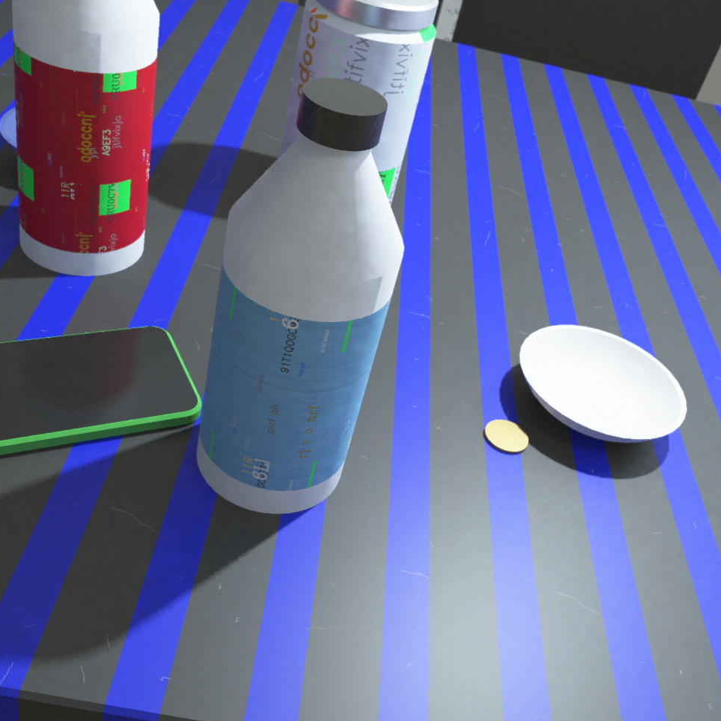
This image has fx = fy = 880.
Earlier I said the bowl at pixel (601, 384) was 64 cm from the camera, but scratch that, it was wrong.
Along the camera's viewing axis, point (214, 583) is 35 cm out.
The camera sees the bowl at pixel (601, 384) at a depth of 51 cm.
